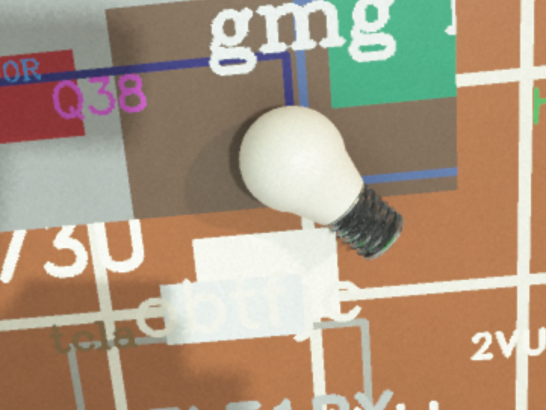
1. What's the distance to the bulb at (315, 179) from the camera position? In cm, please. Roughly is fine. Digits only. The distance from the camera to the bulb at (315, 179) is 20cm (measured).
20
